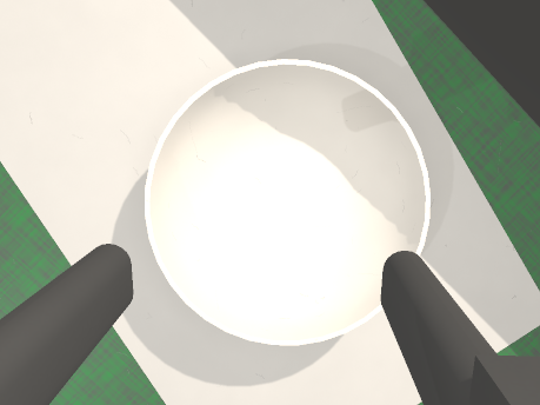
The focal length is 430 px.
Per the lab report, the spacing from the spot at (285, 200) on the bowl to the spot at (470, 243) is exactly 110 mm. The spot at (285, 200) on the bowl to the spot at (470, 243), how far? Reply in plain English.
I get 110 mm.
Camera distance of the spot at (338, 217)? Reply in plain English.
240 mm from the camera.
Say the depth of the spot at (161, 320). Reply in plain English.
245 mm from the camera.
